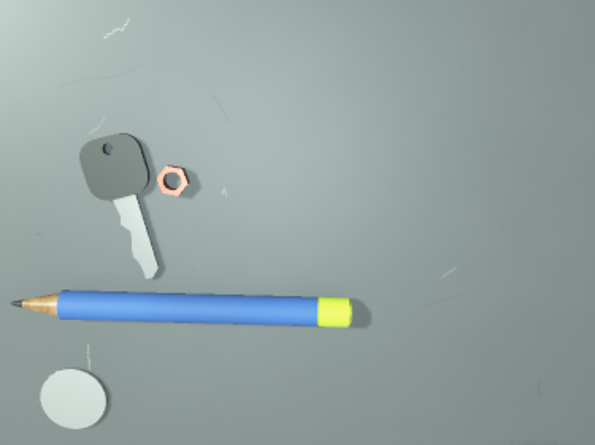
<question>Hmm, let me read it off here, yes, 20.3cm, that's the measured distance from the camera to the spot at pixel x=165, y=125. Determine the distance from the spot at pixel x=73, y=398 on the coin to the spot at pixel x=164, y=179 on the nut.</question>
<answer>Approx. 9.4cm.</answer>
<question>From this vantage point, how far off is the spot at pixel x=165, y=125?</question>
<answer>20.3cm.</answer>
